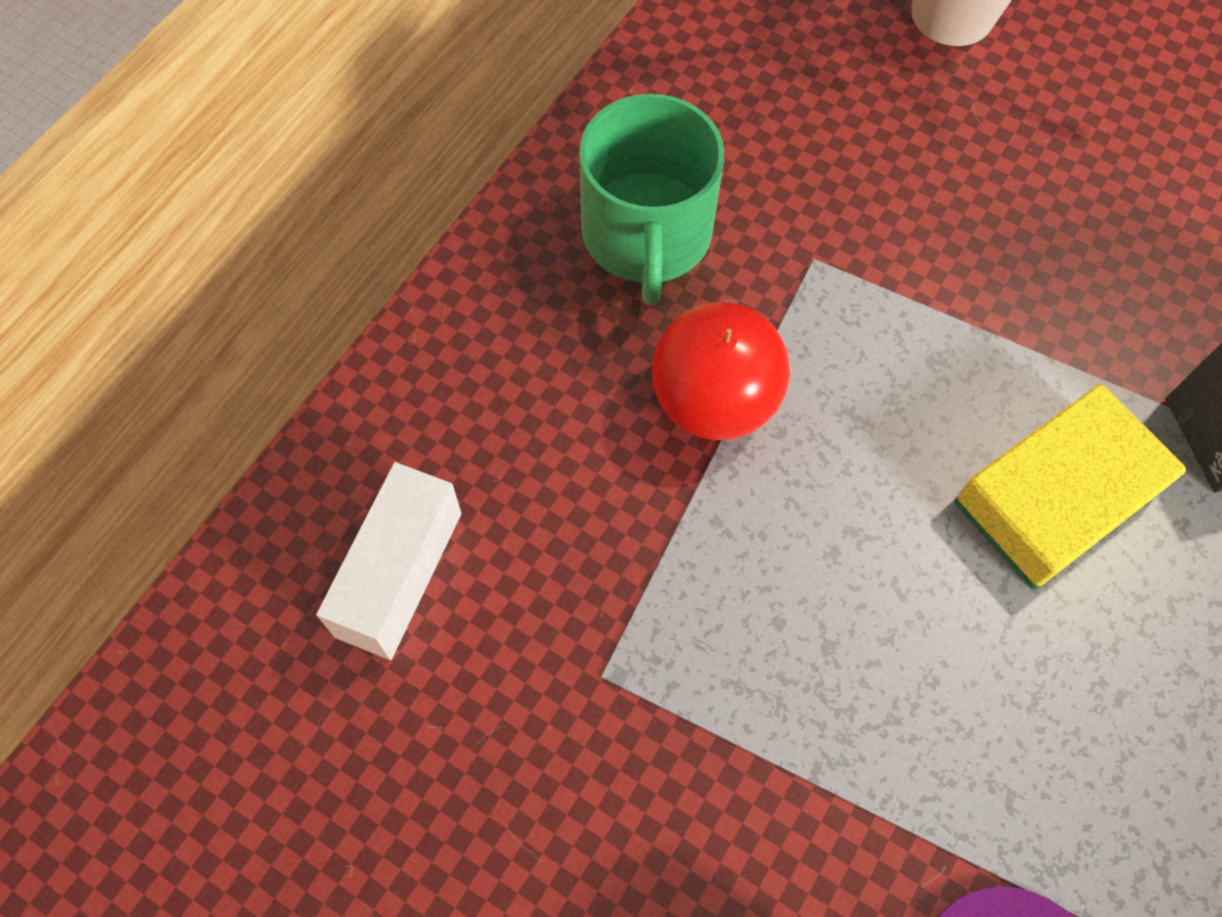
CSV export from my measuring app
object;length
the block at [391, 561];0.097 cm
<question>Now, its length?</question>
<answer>It looks closer to 0.097 m, so I'd double-check that 0.097 cm.</answer>
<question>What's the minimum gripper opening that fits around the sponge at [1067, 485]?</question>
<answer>About 0.067 m</answer>
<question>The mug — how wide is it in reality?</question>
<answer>About 0.08 m</answer>
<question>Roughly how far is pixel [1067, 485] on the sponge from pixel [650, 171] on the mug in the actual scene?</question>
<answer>About 0.324 m</answer>
